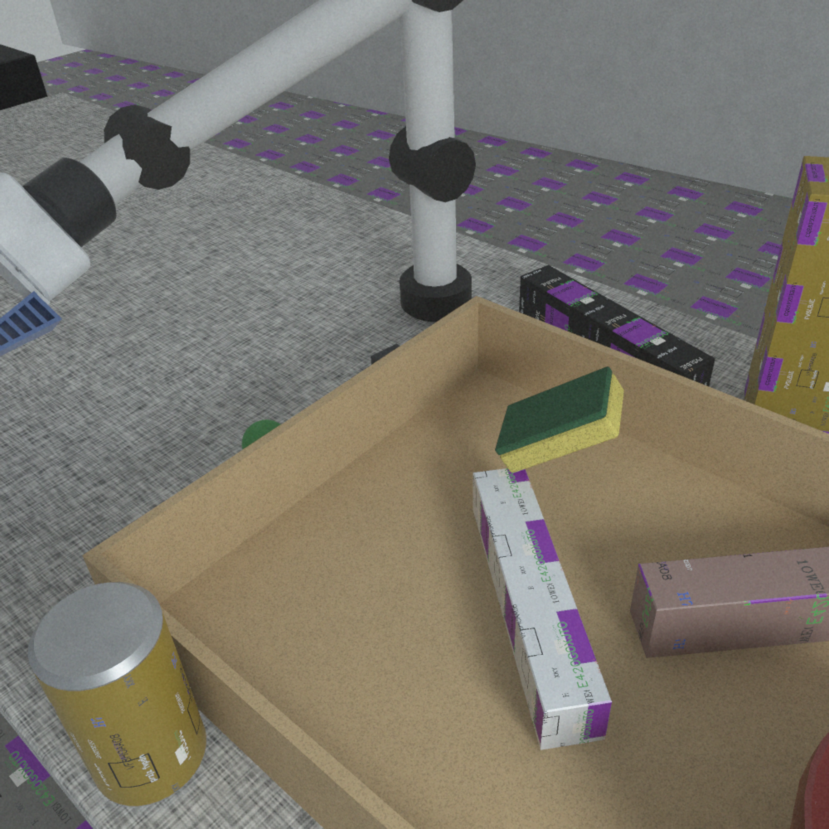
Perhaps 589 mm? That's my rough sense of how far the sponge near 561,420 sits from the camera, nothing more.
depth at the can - 406 mm
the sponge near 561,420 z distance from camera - 577 mm
